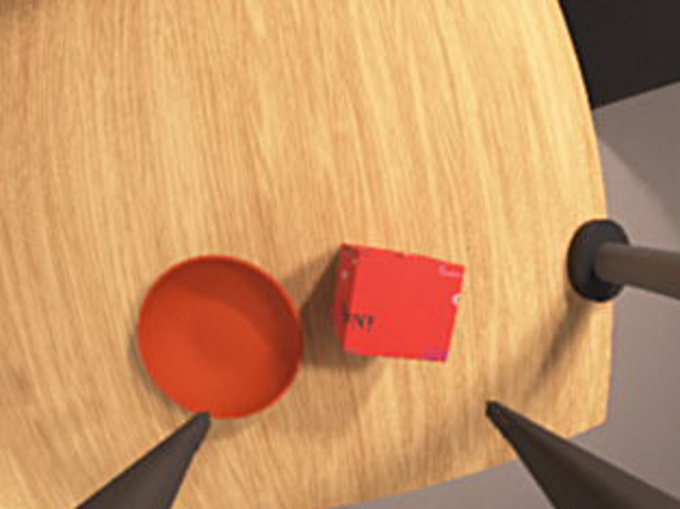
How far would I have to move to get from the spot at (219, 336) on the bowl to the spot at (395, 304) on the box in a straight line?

Approx. 17 centimetres.

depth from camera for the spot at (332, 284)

Approx. 34 centimetres.

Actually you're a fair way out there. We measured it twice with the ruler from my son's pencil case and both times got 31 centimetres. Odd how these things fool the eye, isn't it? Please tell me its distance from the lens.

31 centimetres.

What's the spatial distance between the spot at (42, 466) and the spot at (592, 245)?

Approx. 61.1 centimetres.

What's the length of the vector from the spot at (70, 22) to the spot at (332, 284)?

Approx. 35.6 centimetres.

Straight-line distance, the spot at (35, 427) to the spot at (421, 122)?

Approx. 47.9 centimetres.

